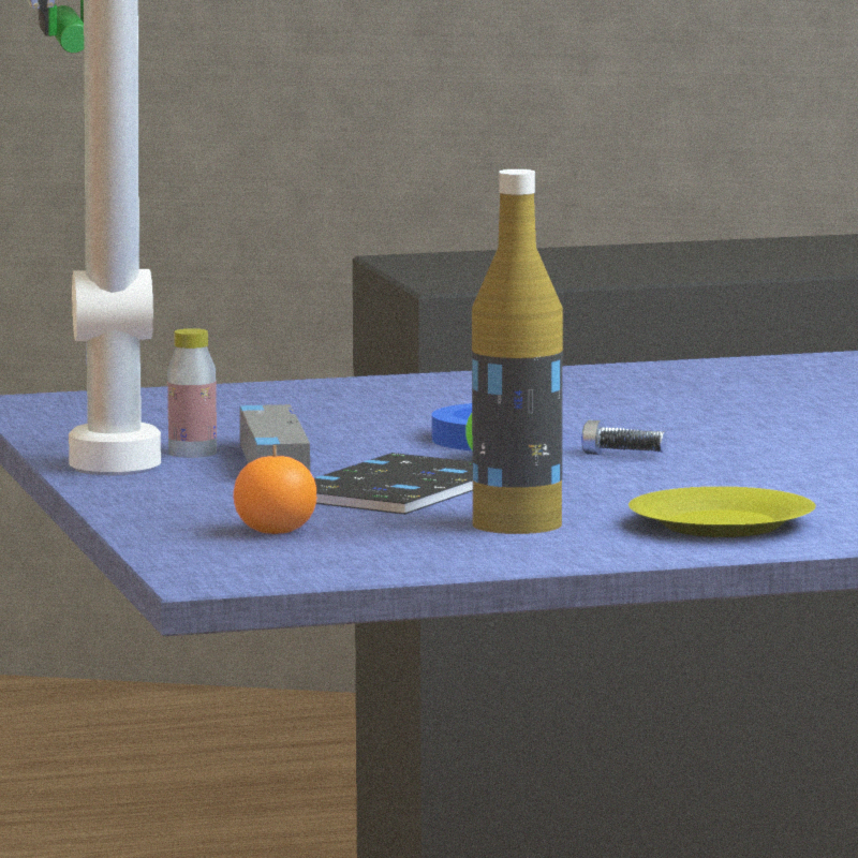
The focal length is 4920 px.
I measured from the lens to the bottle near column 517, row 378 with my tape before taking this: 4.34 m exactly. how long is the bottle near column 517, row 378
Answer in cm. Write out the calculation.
Depth ≈ 434.0 cm (as stated)
Edge pixels: (516, 169), (516, 533)
Size in pixels = 533 - 169 = 364 px
True size = depth × size in pixels / focal length = 434.0 × 364 / 4920 = 32.1 cm
